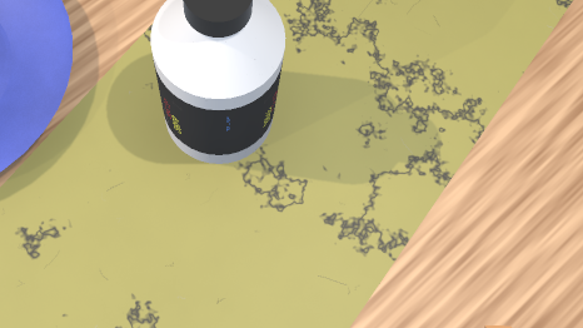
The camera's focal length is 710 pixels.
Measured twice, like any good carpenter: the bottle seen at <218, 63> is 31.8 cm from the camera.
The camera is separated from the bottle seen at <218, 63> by 31.8 cm.
